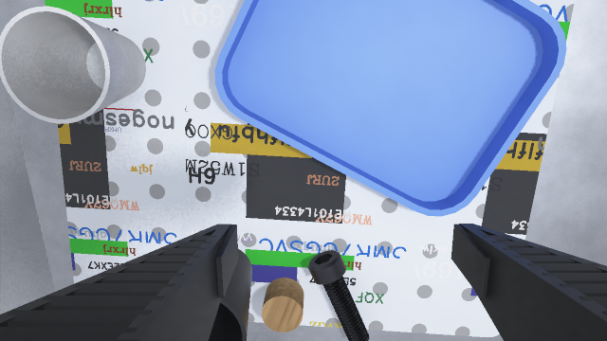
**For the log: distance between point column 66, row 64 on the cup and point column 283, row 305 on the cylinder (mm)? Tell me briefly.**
The distance is about 262 millimeters.

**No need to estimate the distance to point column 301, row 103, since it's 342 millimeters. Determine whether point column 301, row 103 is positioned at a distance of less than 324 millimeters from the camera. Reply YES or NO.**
NO

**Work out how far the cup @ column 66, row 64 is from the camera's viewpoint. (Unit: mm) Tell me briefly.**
317 millimeters from the camera.

